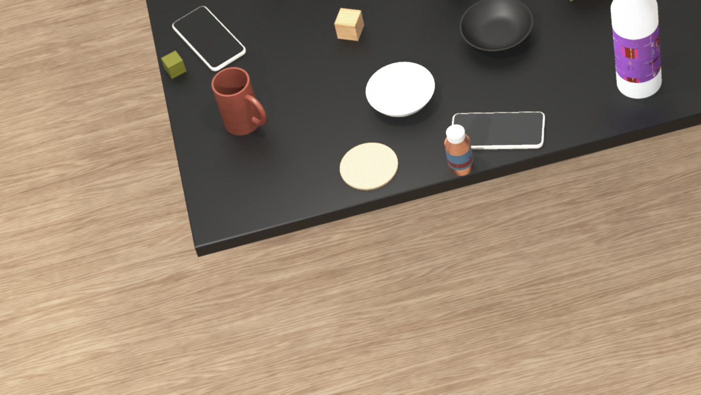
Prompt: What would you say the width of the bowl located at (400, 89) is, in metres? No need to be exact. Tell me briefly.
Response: roughly 0.1m

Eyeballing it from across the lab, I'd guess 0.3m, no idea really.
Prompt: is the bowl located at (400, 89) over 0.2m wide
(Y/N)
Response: N

